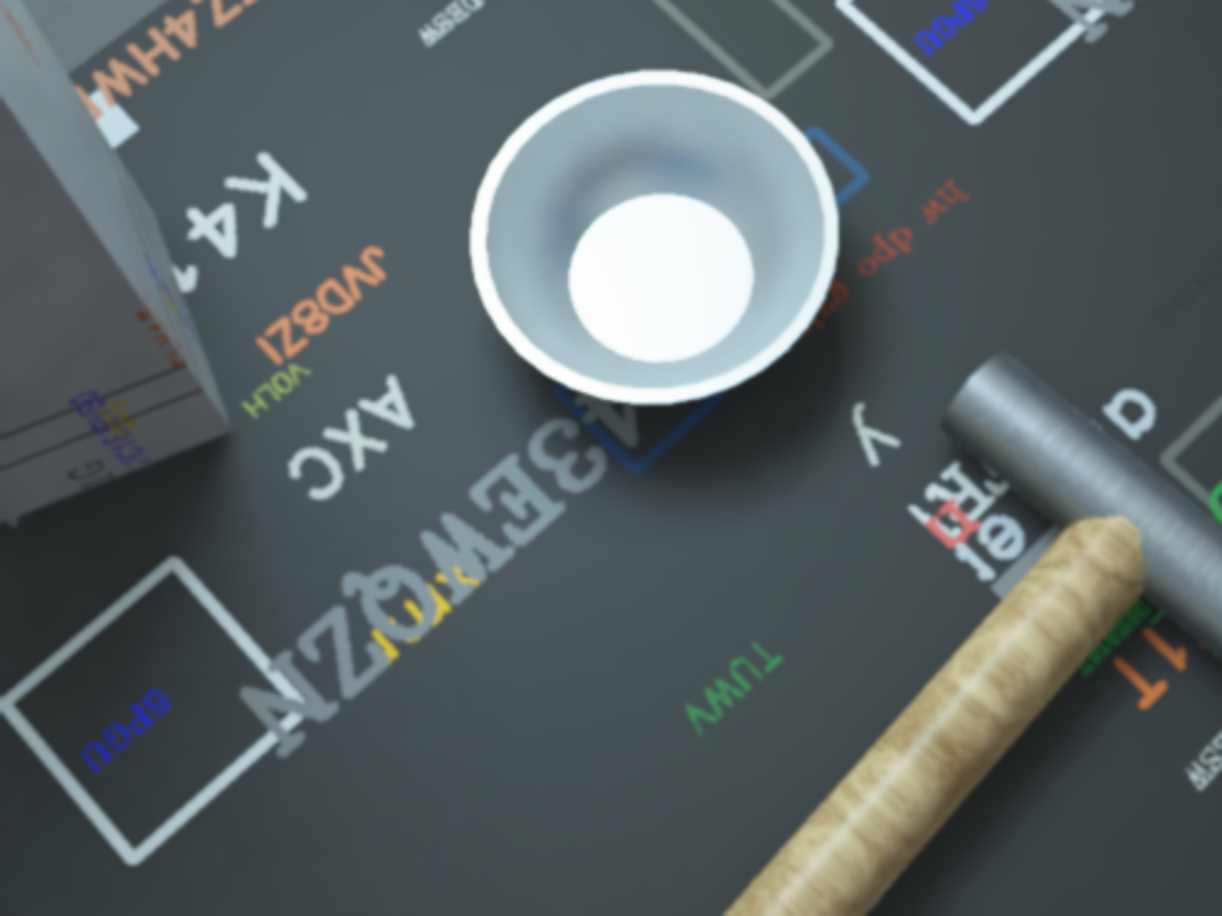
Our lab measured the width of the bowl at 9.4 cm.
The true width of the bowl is 9.4 cm.
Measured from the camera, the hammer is 53.2 cm away.
